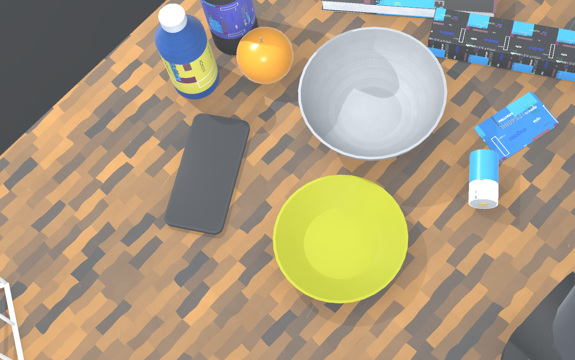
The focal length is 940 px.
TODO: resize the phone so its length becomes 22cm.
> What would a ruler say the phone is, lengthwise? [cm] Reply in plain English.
Estimated 14.8cm.
